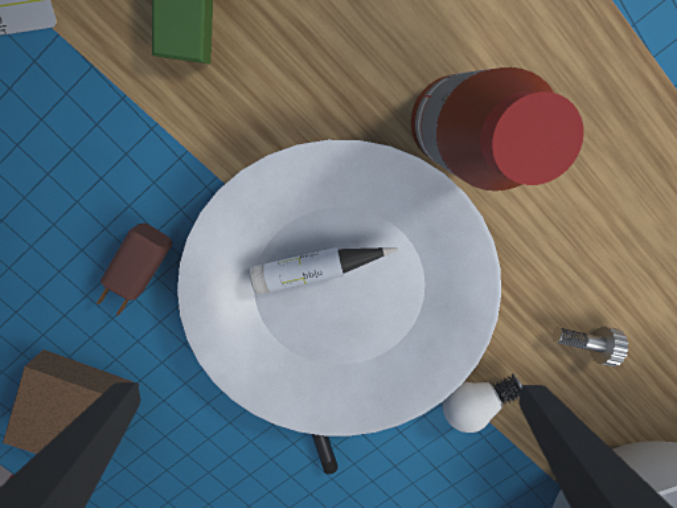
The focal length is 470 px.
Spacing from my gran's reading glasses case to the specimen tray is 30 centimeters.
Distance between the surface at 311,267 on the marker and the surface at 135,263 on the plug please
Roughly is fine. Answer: About 10 centimeters.
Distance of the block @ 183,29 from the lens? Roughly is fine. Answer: The block @ 183,29 sits about 22 centimeters away.
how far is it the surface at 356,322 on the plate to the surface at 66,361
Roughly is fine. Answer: roughly 19 centimeters
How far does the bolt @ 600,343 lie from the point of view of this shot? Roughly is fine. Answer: The bolt @ 600,343 sits about 29 centimeters away.
